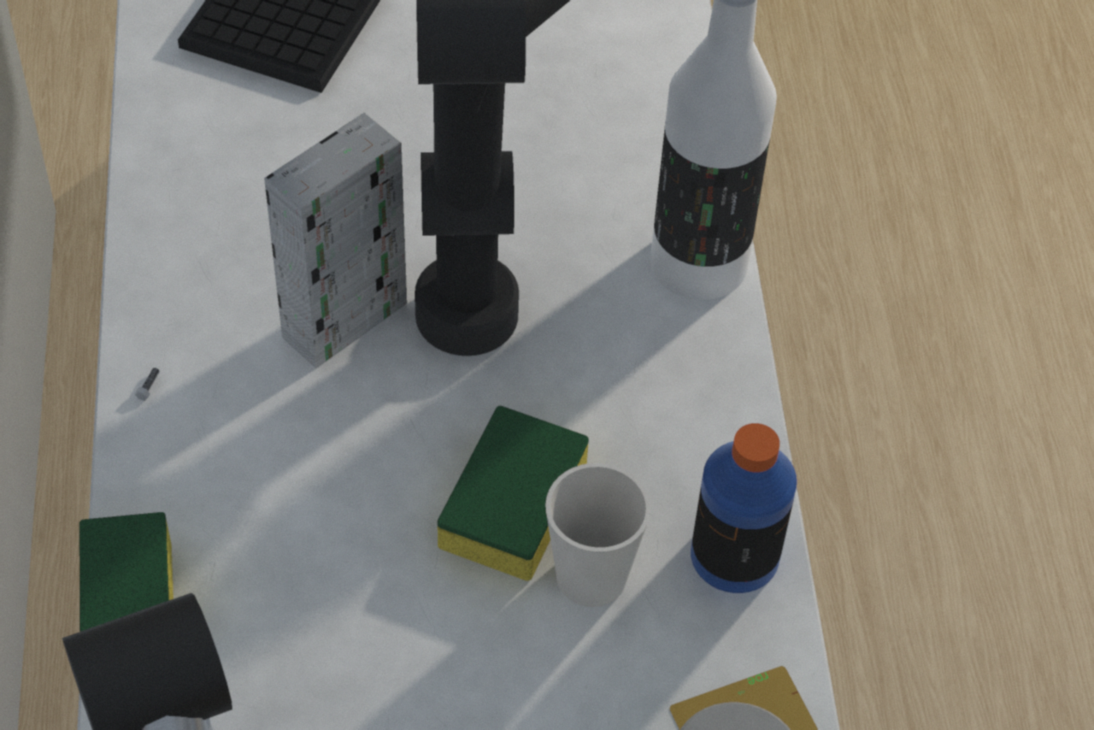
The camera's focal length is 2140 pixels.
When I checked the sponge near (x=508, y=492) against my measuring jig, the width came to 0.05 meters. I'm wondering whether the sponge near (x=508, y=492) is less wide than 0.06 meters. yes
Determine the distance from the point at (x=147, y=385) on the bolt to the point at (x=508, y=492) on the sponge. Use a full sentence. The point at (x=147, y=385) on the bolt and the point at (x=508, y=492) on the sponge are 0.22 meters apart.
